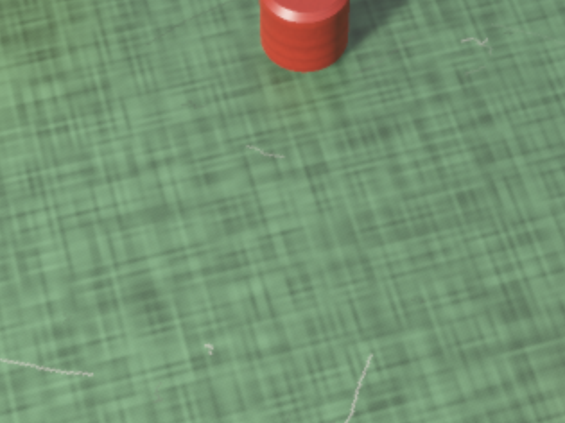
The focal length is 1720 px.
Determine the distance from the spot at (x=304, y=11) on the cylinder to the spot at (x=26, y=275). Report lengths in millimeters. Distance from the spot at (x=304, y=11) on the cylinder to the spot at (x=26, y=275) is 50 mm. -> 50 mm
